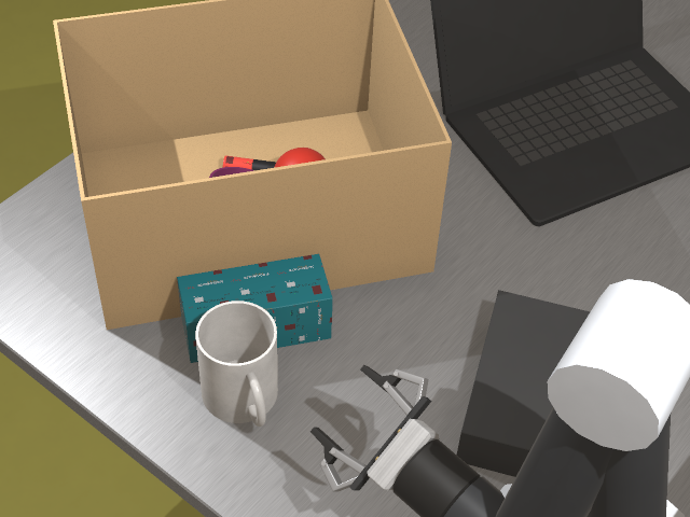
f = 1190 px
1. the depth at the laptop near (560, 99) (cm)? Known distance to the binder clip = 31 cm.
About 166.2 cm.
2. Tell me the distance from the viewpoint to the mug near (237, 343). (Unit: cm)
About 134.2 cm.
